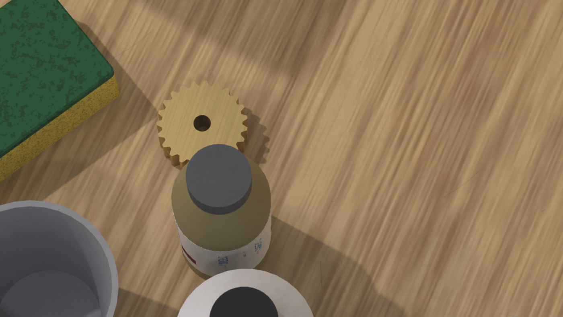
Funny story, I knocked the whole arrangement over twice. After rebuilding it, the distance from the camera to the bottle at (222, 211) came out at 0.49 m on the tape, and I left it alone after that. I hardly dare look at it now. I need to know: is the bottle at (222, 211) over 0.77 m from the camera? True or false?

false

